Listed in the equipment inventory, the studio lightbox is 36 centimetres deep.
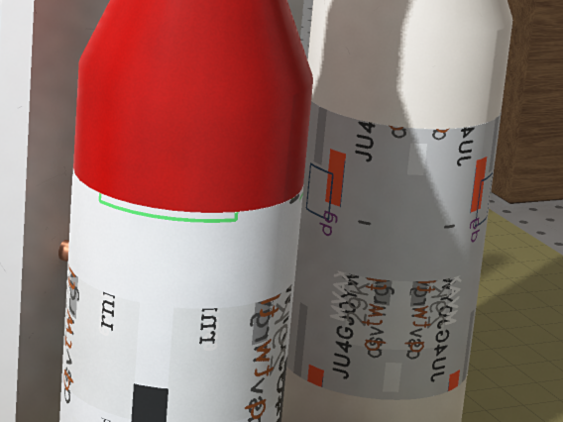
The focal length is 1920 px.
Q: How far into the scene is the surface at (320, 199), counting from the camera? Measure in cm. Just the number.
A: 73.2
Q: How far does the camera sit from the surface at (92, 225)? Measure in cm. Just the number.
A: 61.5
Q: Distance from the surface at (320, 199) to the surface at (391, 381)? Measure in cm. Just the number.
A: 7.6
